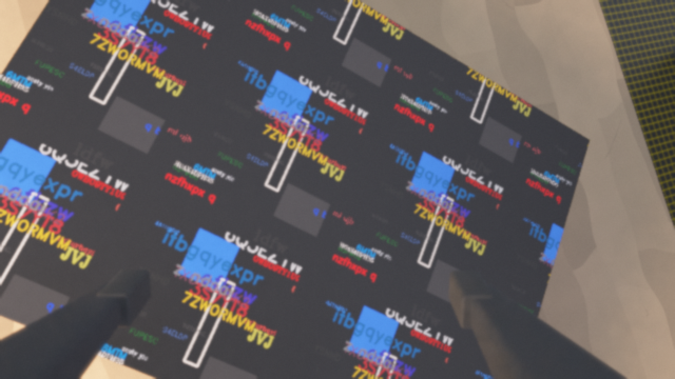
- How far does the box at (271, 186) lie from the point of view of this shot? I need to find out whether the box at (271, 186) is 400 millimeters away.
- approx. 253 millimeters
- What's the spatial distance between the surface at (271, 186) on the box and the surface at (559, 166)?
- approx. 143 millimeters
